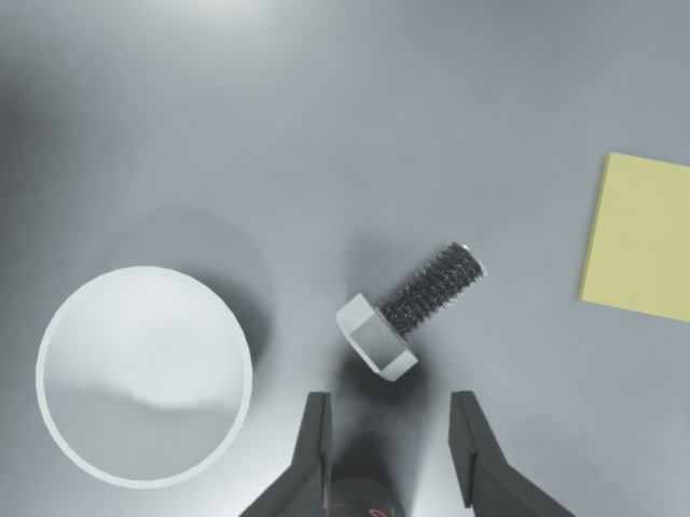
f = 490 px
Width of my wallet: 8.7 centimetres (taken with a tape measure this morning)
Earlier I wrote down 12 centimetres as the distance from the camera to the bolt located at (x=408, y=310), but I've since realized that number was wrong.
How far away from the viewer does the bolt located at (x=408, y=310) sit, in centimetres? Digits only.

19

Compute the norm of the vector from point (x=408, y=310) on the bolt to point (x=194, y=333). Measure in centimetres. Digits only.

9.4

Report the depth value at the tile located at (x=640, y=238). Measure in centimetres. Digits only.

20.5

